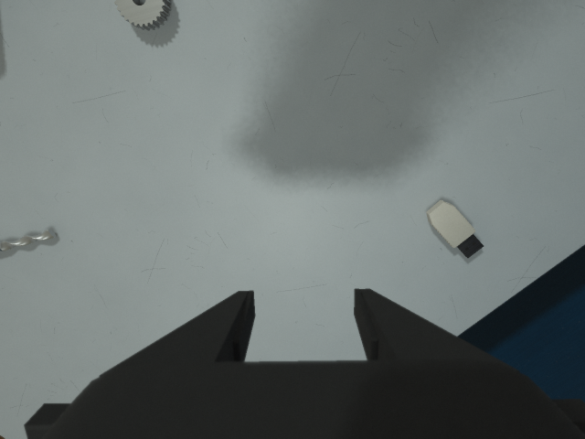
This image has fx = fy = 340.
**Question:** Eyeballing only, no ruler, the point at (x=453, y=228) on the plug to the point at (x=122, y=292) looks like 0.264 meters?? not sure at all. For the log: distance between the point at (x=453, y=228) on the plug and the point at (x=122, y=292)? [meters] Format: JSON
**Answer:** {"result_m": 0.223}

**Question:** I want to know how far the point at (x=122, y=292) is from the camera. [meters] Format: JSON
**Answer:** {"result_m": 0.24}

